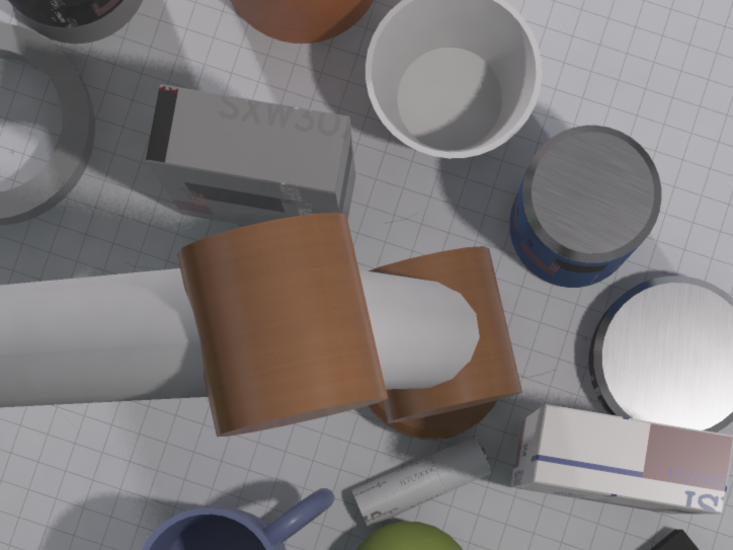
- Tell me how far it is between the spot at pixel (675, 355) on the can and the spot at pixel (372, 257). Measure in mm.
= 167
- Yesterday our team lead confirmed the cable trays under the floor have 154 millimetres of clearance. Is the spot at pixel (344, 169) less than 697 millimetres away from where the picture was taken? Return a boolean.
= false
